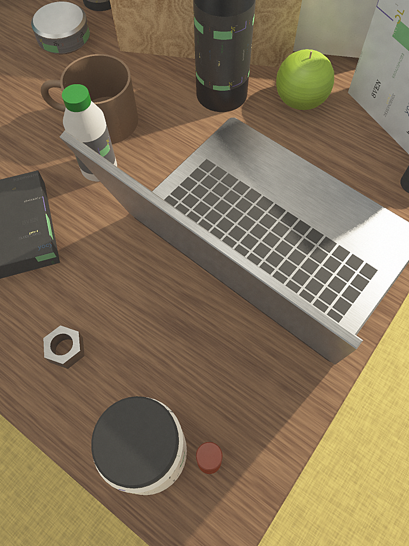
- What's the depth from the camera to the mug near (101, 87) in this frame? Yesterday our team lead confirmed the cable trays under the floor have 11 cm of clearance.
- 69 cm
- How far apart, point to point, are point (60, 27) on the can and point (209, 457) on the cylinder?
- 65 cm
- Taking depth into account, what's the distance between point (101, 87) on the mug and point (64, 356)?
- 40 cm
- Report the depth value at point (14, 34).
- 77 cm
